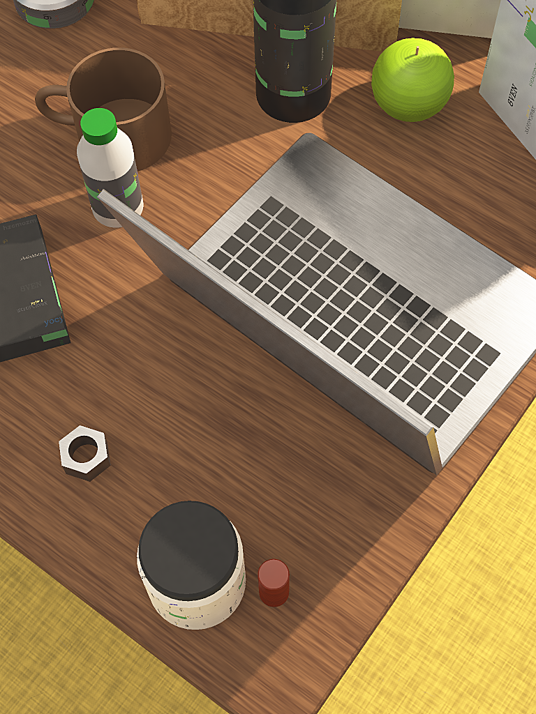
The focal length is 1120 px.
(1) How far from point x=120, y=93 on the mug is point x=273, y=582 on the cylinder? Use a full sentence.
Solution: Point x=273, y=582 on the cylinder and point x=120, y=93 on the mug are 0.532m apart.
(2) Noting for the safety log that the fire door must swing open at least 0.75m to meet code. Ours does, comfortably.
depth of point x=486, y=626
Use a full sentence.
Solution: Along the camera's viewing axis, point x=486, y=626 is 1.566m out.
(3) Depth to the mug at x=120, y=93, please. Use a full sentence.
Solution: The z-distance from the camera to the mug at x=120, y=93 is 1.12m.
